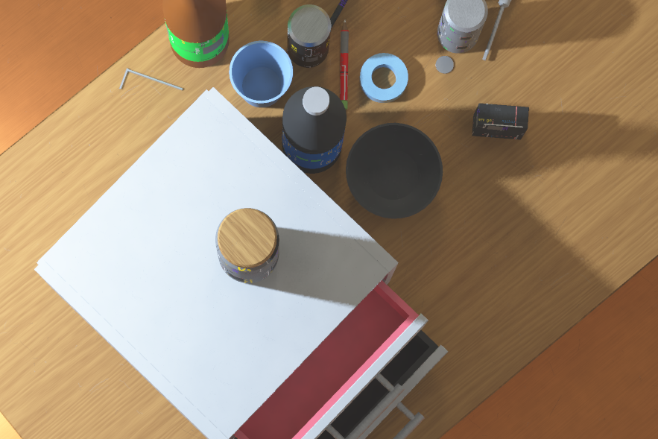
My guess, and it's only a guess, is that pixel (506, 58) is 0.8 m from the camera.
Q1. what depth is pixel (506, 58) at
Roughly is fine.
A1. 2.9 m.

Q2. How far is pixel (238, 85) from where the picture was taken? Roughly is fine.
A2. 2.8 m.

